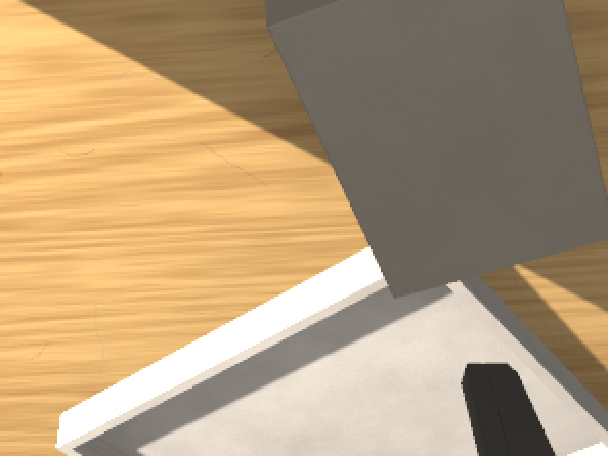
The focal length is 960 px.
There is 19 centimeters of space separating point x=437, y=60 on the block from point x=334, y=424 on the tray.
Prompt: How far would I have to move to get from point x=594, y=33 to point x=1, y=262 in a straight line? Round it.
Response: 18 centimeters.

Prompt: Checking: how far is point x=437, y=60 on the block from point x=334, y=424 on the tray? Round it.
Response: 19 centimeters.

